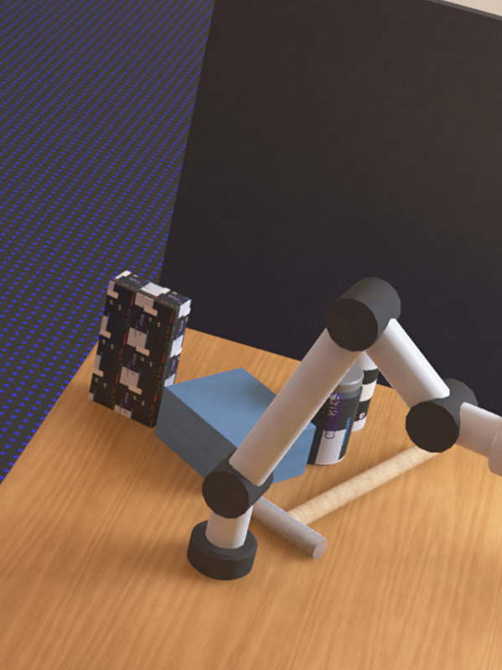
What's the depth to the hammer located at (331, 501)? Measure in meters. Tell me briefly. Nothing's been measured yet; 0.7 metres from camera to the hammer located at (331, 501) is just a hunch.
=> 2.2 metres from the camera.
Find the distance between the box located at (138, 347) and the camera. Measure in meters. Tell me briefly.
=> The depth is 2.2 metres.
